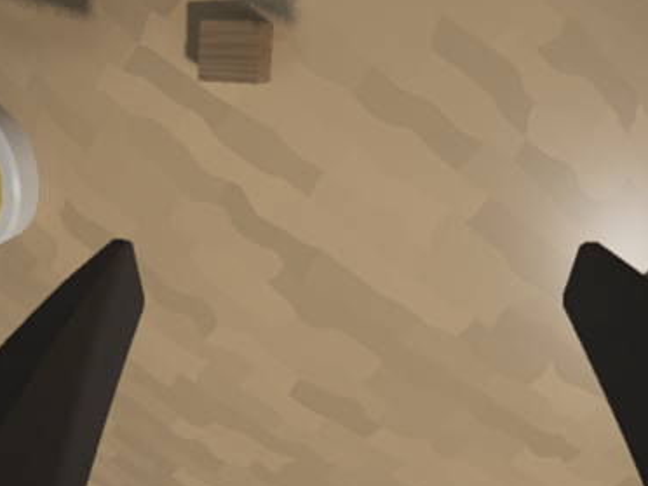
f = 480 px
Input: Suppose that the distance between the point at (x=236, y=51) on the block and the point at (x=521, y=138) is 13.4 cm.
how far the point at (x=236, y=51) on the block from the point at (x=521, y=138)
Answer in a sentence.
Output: It comes to 13.4 cm.
